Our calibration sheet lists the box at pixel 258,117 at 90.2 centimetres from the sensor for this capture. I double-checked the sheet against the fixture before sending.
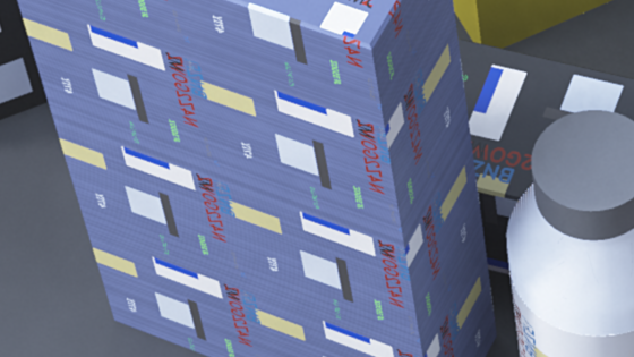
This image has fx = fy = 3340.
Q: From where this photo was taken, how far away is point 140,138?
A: That's 94.4 centimetres.
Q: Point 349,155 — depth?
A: The camera is 89.5 centimetres from point 349,155.
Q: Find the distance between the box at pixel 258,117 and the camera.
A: The depth is 90.2 centimetres.
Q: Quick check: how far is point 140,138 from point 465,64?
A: I get 13.4 centimetres.
